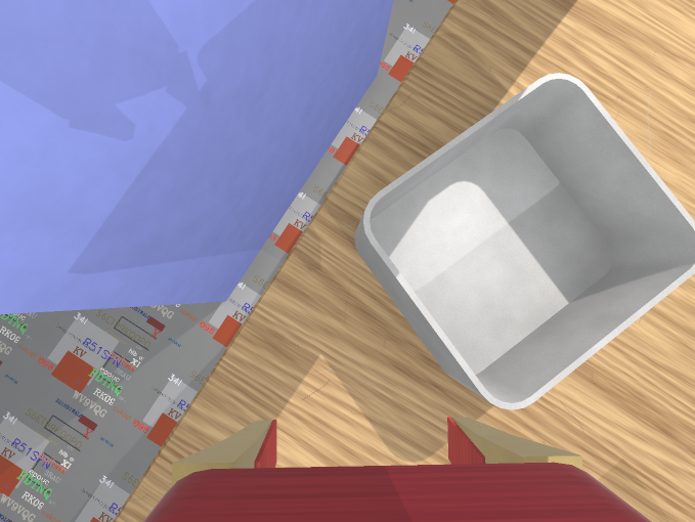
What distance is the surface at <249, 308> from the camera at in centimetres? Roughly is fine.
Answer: 109
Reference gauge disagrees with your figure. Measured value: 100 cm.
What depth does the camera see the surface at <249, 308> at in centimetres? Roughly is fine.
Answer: 100
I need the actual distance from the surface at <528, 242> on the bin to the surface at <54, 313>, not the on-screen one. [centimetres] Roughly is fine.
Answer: 126
